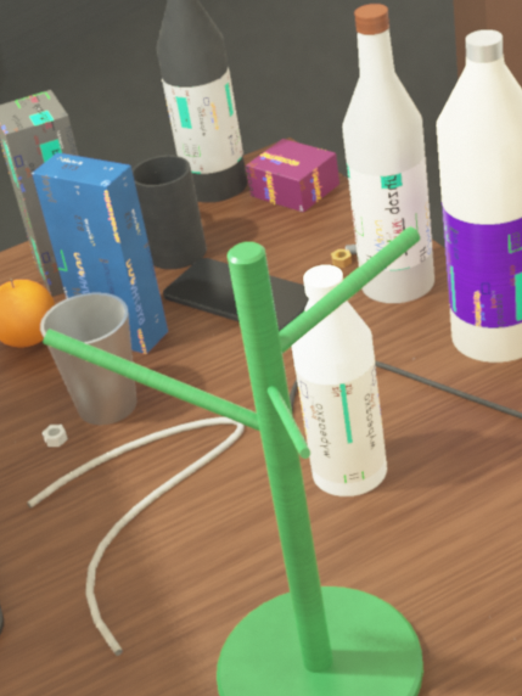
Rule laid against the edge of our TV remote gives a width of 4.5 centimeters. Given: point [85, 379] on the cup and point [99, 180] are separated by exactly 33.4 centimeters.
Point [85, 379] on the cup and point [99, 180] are 33.4 centimeters apart.
